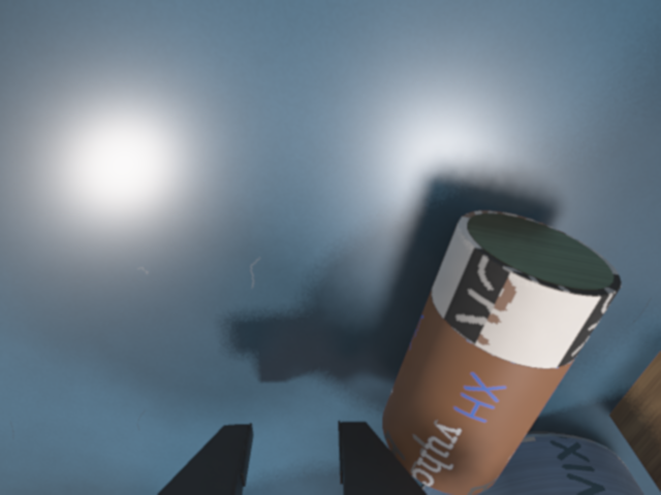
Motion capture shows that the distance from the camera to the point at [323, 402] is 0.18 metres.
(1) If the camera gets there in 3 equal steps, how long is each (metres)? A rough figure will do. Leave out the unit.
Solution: 0.06
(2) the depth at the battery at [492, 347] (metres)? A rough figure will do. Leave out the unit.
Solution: 0.11
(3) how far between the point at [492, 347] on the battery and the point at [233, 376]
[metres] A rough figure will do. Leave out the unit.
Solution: 0.1
